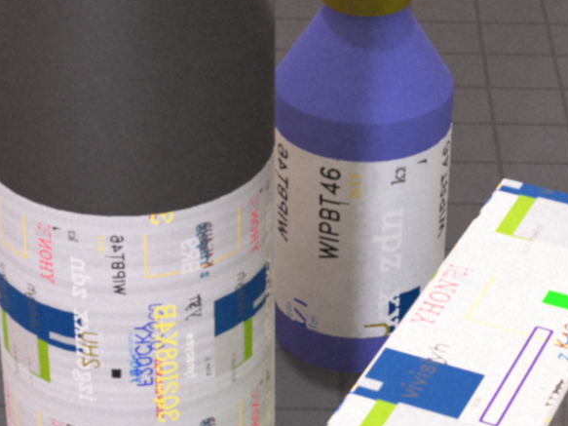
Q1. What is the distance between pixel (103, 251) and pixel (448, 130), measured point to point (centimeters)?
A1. roughly 19 cm

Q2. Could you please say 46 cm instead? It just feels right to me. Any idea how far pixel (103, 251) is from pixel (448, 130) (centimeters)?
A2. roughly 19 cm

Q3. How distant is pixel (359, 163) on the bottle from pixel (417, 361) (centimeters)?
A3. roughly 27 cm

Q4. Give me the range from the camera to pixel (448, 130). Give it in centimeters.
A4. roughly 61 cm

